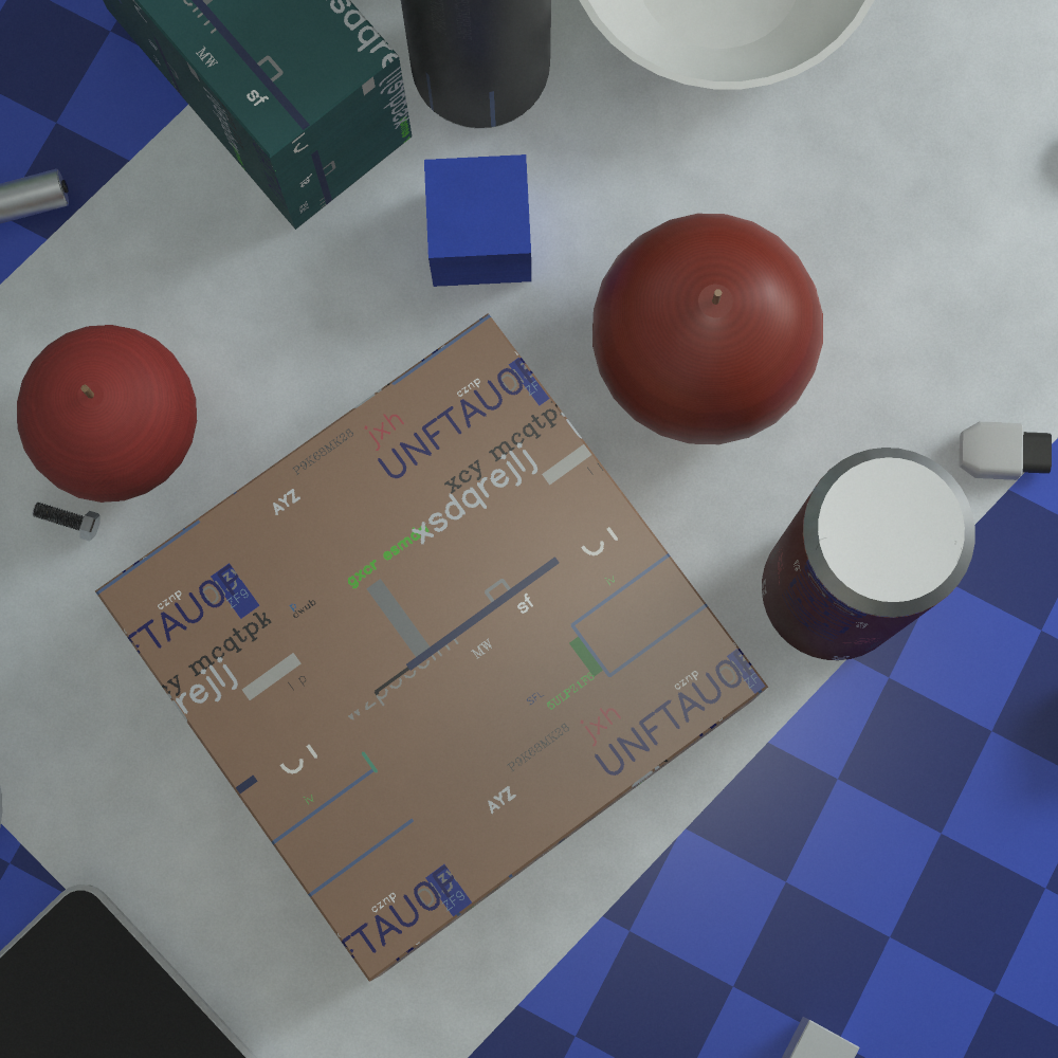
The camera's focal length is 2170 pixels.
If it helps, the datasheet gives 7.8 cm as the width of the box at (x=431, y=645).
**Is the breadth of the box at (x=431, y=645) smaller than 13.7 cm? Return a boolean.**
True

